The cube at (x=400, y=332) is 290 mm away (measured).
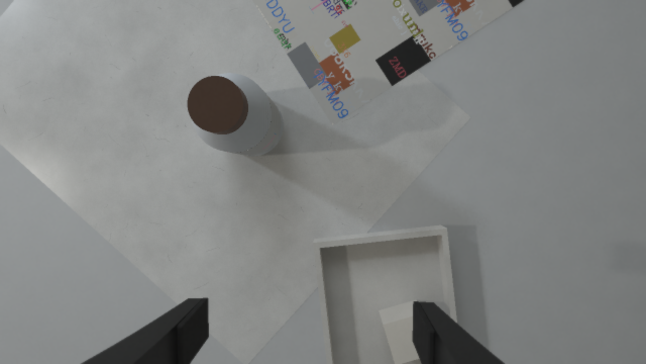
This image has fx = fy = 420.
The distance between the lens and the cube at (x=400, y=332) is 290 mm.
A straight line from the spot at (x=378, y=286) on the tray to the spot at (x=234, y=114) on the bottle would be 175 mm long.
